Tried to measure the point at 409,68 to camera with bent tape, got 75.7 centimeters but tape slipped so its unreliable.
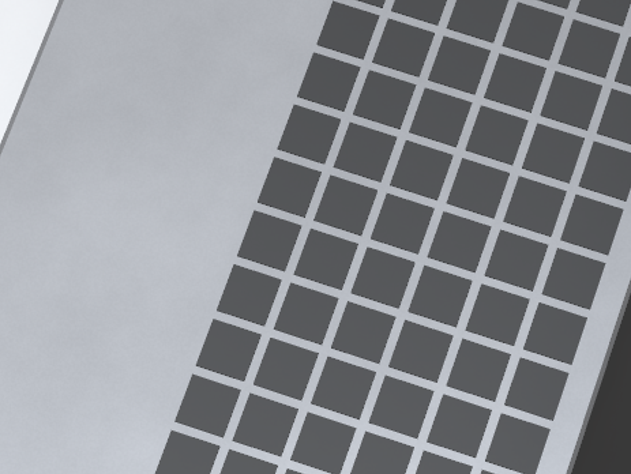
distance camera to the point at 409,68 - 98.1 centimeters.
